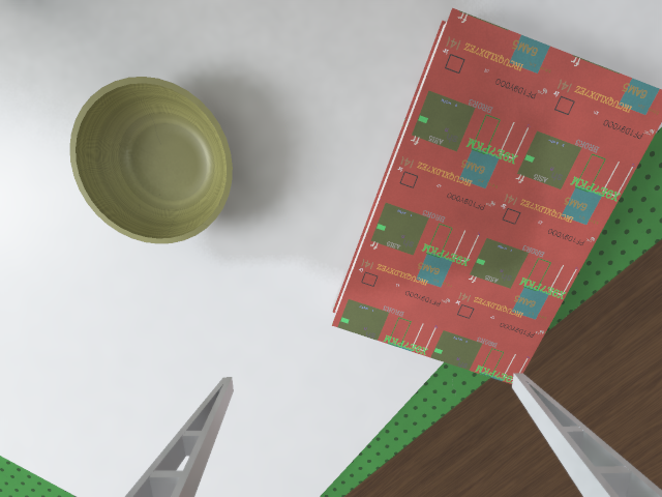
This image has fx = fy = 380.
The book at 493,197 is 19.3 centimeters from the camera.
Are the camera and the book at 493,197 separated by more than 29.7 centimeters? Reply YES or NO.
NO
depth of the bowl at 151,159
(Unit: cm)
20.7 centimeters
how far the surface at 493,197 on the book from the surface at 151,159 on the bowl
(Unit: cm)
18.2 centimeters
